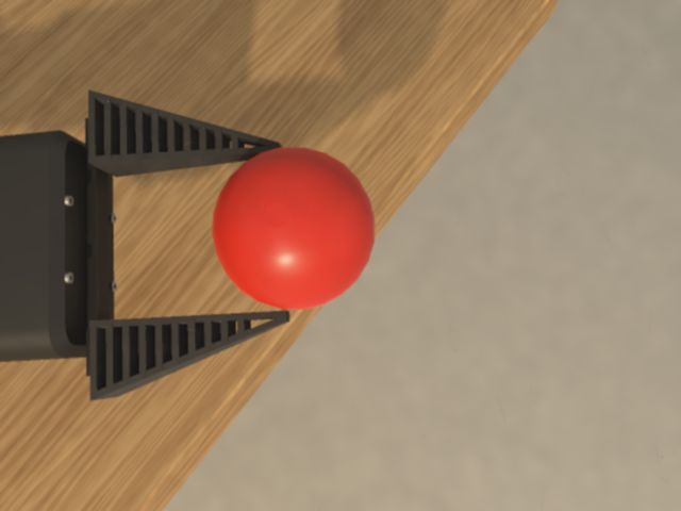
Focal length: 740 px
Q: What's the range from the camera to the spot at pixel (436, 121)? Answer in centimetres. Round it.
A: 52
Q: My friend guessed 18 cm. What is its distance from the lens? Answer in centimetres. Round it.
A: 52
